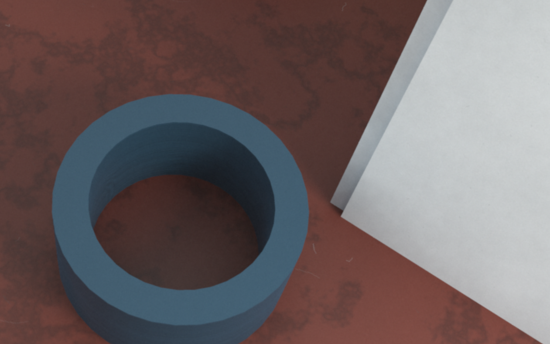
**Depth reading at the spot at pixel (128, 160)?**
40.7 cm

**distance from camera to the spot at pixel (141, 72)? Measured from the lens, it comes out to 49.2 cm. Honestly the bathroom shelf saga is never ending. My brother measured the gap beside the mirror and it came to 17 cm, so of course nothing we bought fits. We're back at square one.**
49.2 cm

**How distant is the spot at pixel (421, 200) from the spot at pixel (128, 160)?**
13.7 cm

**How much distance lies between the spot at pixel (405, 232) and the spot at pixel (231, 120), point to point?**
10.1 cm

